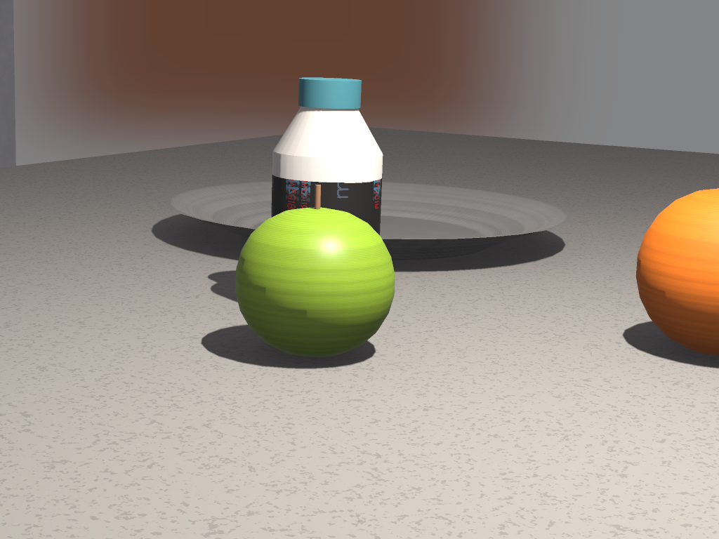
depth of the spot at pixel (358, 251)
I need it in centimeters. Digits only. 51.5
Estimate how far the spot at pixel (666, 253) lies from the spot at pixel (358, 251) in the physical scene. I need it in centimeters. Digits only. 13.7
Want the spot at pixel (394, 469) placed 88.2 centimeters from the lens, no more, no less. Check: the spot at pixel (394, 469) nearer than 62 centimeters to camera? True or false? true
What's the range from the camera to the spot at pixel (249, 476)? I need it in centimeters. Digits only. 39.5
